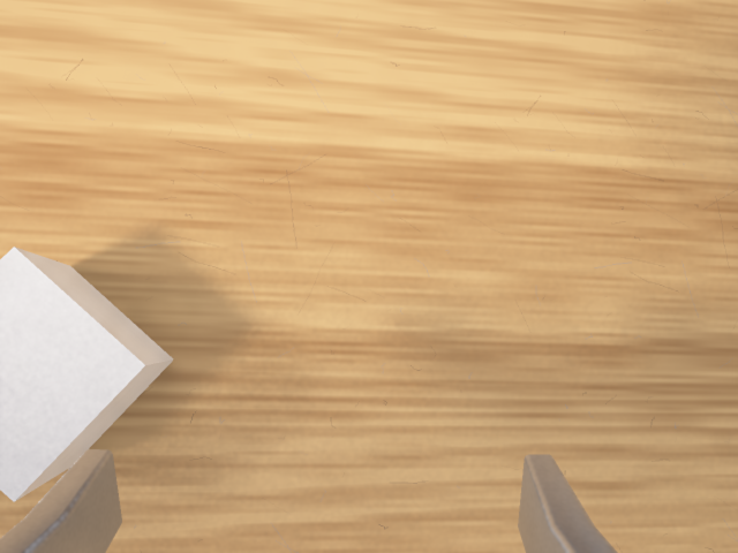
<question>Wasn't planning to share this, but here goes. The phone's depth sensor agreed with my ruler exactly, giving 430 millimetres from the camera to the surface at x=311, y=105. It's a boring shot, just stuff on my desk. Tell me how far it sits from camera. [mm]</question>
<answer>430 millimetres</answer>
